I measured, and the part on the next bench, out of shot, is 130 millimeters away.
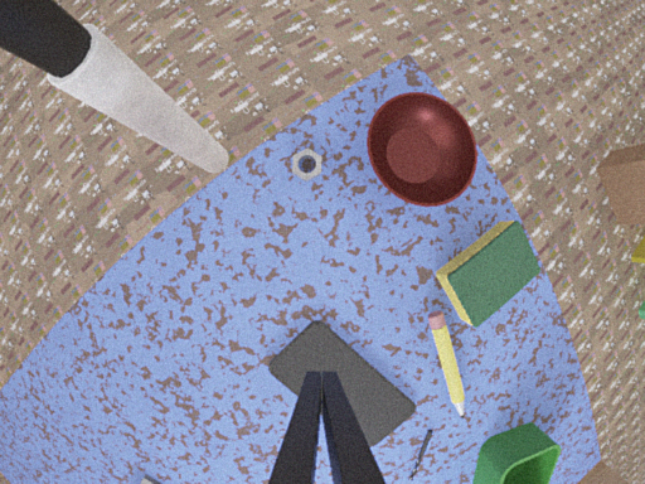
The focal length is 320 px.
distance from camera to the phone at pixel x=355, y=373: 294 millimeters
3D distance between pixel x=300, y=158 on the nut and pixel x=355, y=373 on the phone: 213 millimeters
